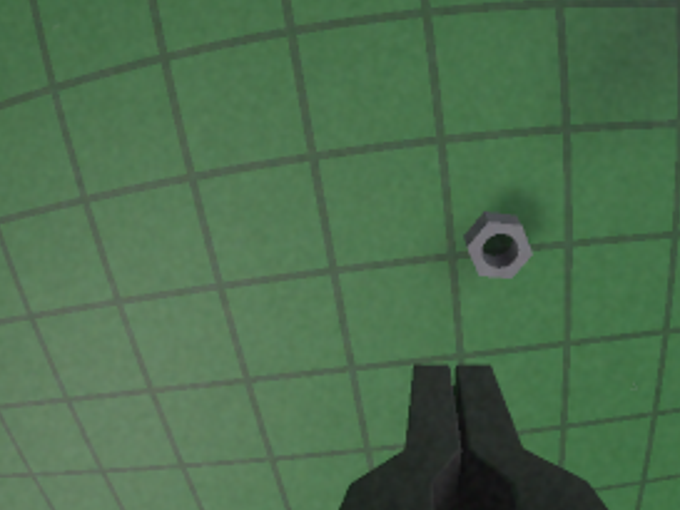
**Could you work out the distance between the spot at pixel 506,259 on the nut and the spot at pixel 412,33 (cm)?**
6.7

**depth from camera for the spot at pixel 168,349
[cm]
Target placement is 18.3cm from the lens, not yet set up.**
19.7

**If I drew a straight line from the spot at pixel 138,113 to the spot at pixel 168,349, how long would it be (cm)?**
7.5

